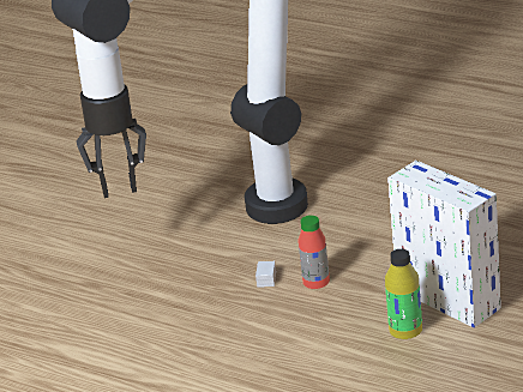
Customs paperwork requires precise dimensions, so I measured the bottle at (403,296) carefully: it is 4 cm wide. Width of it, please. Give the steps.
Actual size ≈ 4.0 cm (given)
There's nothing to calculate: the width is 4.0 cm.
